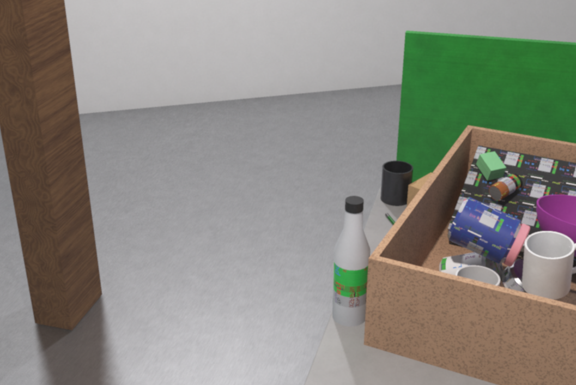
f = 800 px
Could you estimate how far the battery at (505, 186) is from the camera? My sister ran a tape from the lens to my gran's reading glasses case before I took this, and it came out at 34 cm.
156.1 cm
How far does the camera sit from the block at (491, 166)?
160.4 cm
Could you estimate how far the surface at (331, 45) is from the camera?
467 cm
